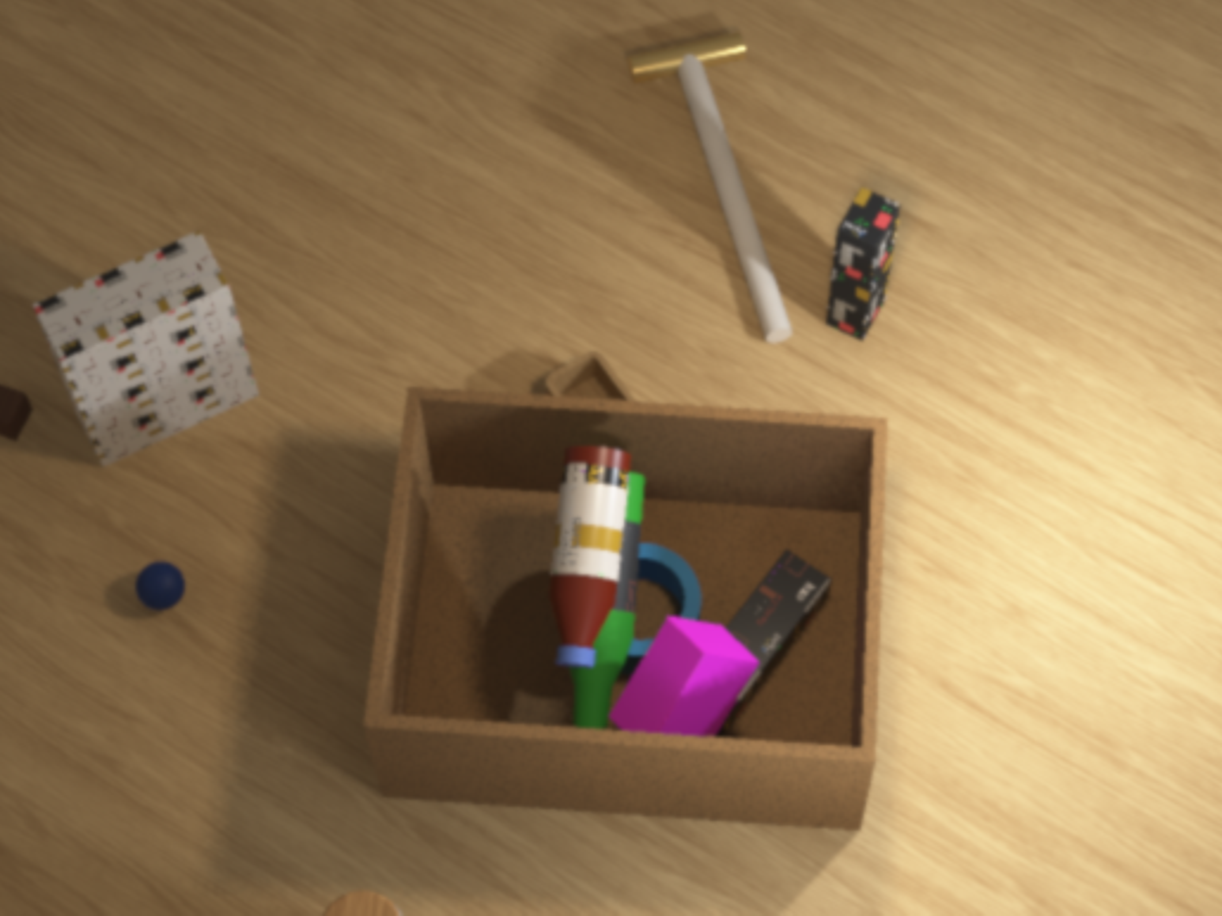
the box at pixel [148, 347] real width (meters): 0.15
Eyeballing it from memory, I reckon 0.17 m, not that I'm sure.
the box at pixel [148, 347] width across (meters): 0.15
